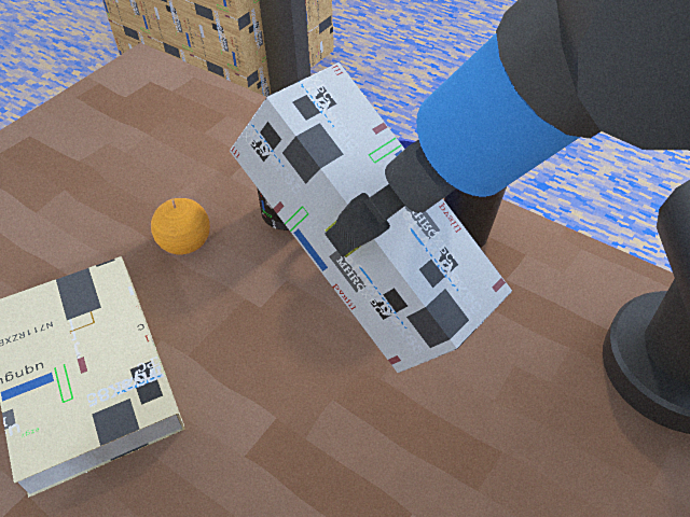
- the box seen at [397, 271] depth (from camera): 44.1 centimetres.
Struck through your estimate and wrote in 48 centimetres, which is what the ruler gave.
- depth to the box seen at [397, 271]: 48 centimetres.
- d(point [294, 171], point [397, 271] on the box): 10.8 centimetres.
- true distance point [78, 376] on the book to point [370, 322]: 31.2 centimetres.
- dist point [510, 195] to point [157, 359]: 178 centimetres.
